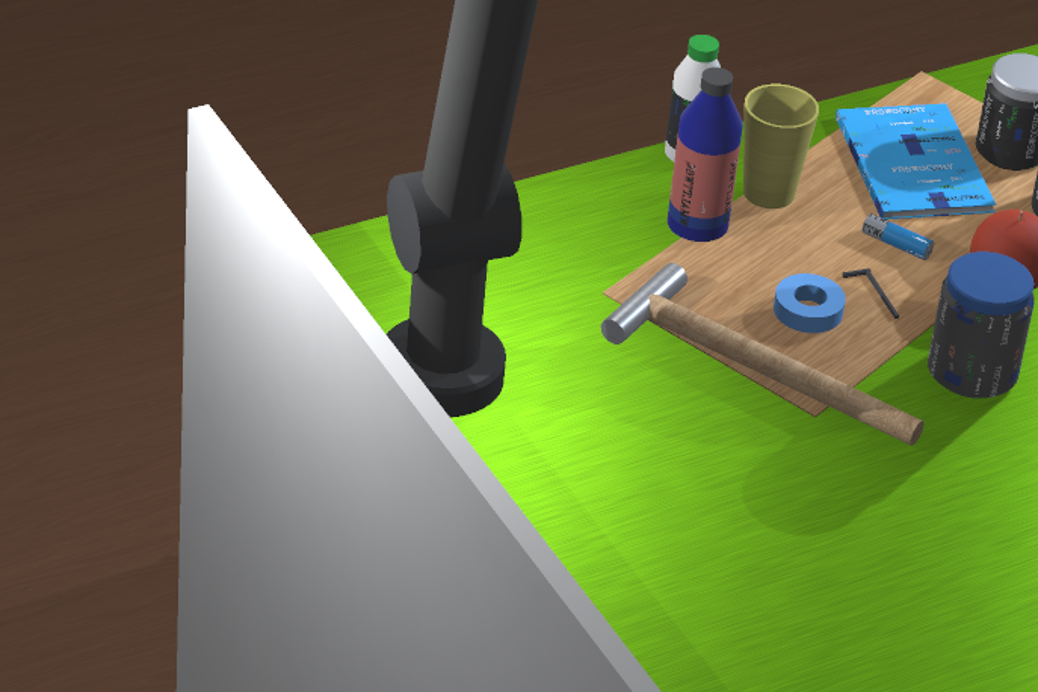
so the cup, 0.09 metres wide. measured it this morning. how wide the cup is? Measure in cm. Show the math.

Physical size = 9.0 cm, as given
No estimate is needed, so the answer is 9.0 cm.
